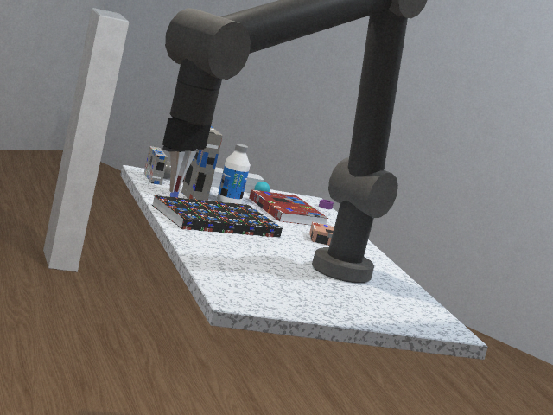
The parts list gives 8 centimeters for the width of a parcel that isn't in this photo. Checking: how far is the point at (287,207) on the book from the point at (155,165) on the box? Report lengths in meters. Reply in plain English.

Straight line: 0.33 meters.

